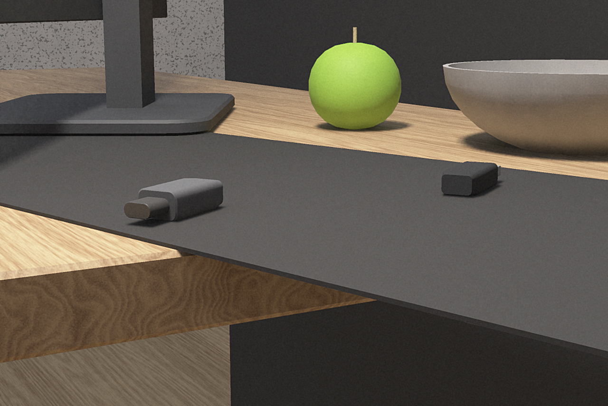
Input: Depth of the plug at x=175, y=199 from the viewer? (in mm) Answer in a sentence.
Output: The plug at x=175, y=199 sits 371 mm from the camera.
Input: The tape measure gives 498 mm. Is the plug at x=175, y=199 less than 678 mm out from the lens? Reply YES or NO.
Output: YES
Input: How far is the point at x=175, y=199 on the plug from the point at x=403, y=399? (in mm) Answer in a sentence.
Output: Measured point to point, the point at x=175, y=199 on the plug and the point at x=403, y=399 are 1216 mm apart.
